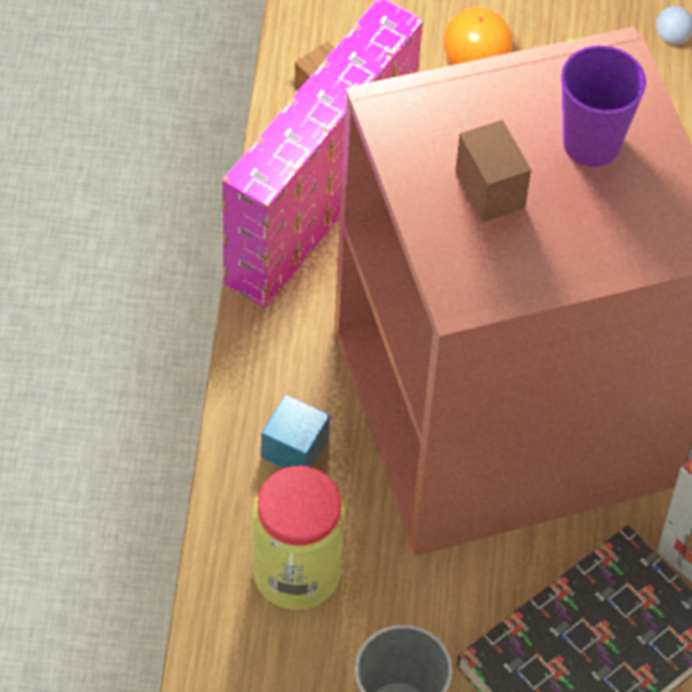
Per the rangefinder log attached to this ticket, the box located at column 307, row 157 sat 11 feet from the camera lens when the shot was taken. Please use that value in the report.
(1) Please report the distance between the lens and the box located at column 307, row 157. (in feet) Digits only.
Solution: 11
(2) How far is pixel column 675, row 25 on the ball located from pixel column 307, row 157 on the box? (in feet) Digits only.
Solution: 2.3
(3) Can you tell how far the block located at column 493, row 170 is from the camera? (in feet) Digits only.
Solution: 9.6
